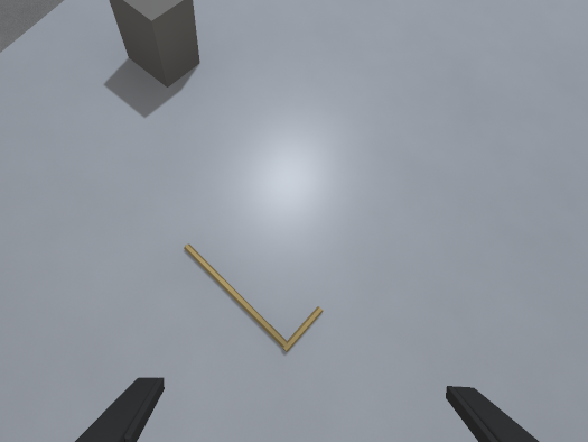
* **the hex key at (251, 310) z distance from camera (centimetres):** 17.8
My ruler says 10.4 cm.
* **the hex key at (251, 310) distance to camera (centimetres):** 10.4
